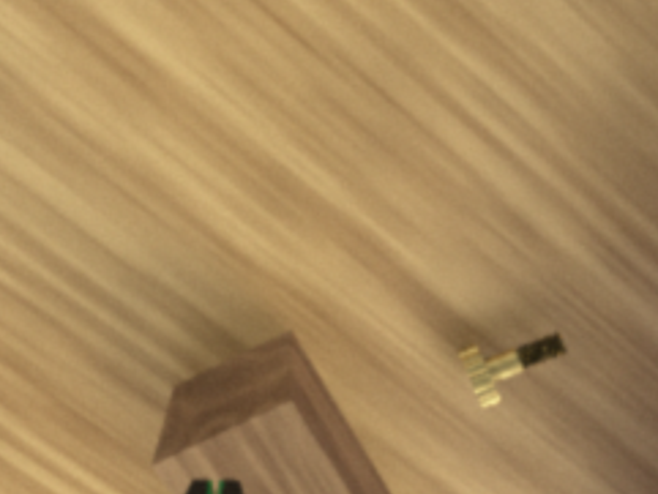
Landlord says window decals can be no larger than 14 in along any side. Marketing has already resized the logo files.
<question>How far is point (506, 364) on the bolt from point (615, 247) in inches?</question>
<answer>1.5</answer>
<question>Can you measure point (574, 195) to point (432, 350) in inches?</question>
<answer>2</answer>
